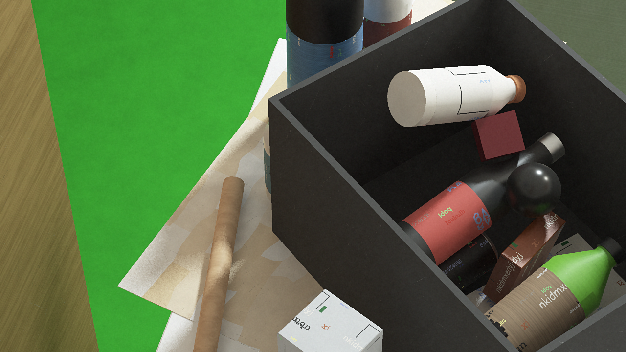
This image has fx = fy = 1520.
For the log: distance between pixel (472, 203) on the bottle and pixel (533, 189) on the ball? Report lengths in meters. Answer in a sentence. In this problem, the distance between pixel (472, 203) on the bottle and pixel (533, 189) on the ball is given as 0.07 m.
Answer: It's 0.07 m, as stated.
